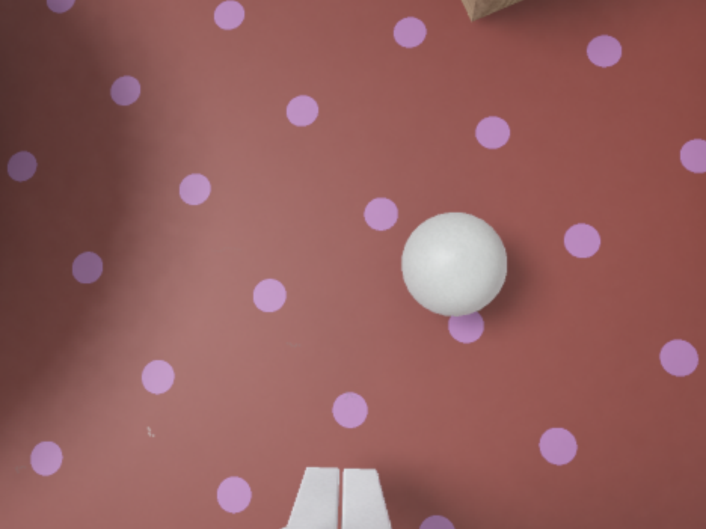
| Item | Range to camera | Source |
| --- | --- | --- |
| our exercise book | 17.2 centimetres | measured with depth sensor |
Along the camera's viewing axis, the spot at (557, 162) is 18.5 centimetres out.
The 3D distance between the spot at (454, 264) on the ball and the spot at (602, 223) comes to 5.4 centimetres.
